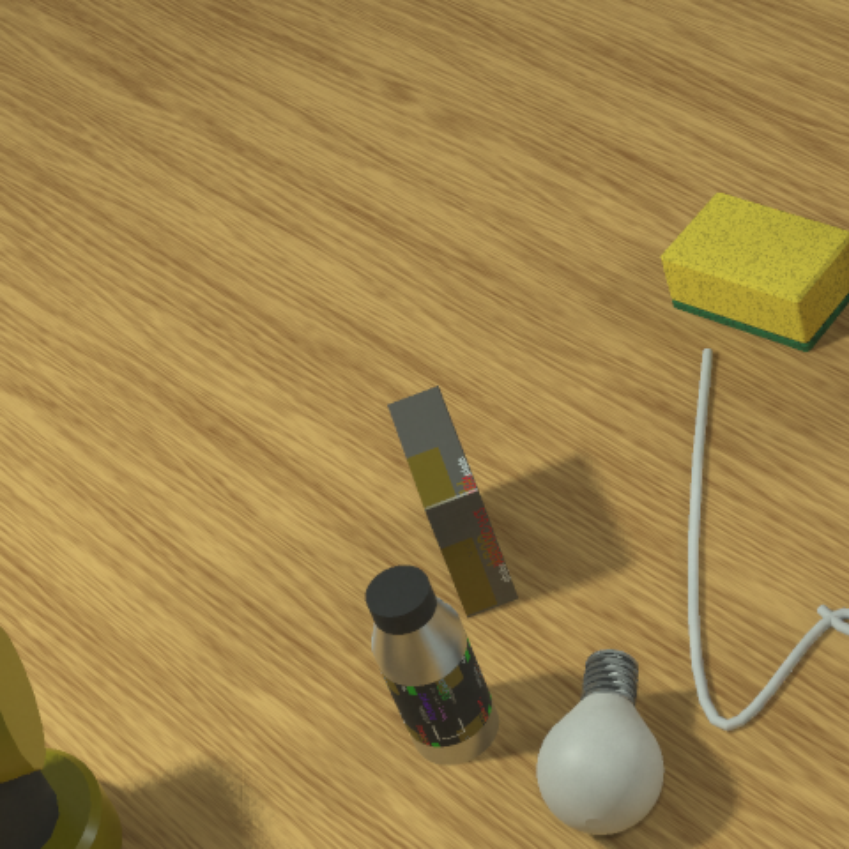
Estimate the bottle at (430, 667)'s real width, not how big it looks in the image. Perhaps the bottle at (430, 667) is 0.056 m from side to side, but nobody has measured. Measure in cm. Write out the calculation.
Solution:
Depth ≈ 104.2 cm
Edges: (385, 682), (472, 646)
Size in pixels = √((472 - 385)² + (682 - 646)²) = 94 px
Focal length ≈ 2270 px
Physical size = depth × size in pixels / focal length = 104.2 × 94 / 2270 = 4.3 cm
